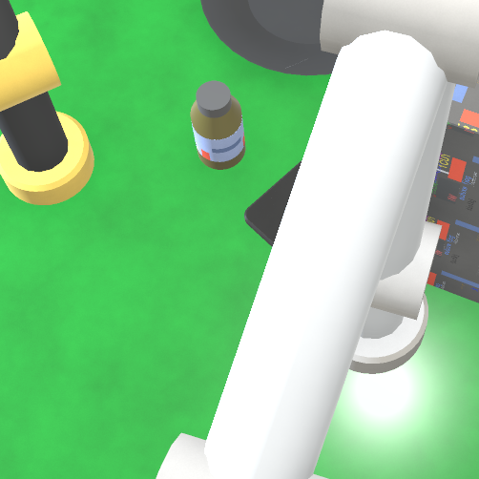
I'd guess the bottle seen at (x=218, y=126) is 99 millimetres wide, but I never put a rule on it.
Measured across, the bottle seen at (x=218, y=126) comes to 43 millimetres.
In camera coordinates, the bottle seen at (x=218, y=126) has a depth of 907 millimetres.
